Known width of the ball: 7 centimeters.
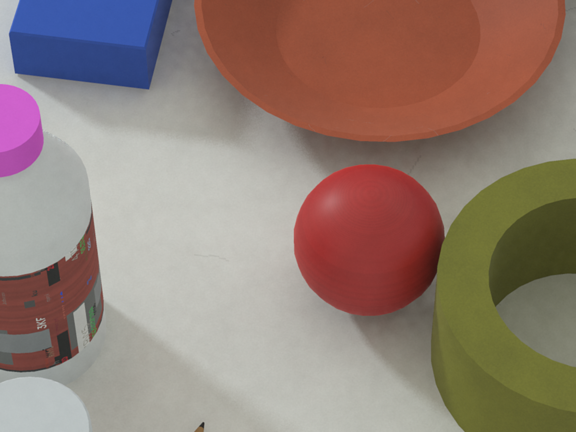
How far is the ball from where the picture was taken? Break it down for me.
True span = 7.0 cm (your figure)
Opposite edges: (295, 223), (439, 256)
Apparent span = sqrt((439 - 295)^2 + (256 - 223)^2) = 148 px
Focal length ≈ 2170 px
Distance = focal length * true span / apparent span = 2170 * 7.0 / 148 = 102.6 cm
